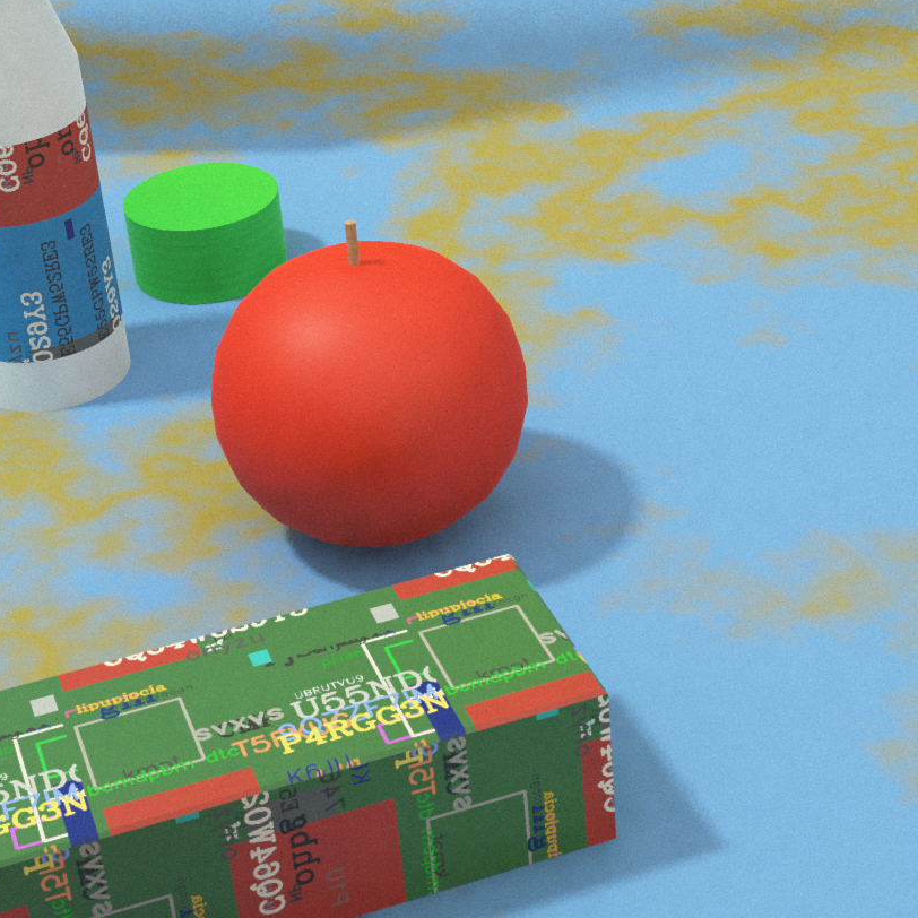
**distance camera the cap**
614 mm

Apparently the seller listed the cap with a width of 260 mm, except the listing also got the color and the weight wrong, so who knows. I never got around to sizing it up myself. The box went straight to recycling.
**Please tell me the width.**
44 mm

